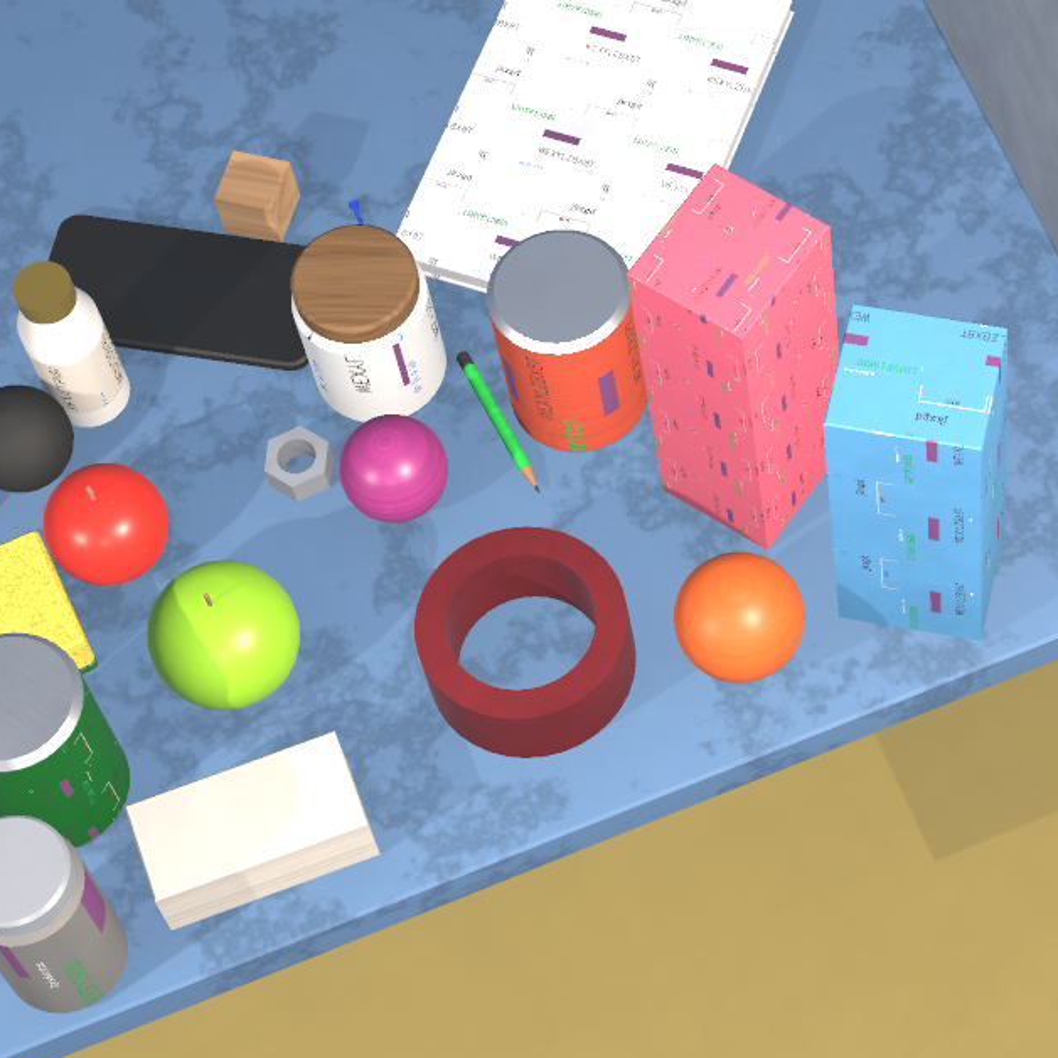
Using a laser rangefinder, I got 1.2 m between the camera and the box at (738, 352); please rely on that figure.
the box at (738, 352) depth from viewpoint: 1.2 m
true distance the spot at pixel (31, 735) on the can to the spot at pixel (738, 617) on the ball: 0.26 m
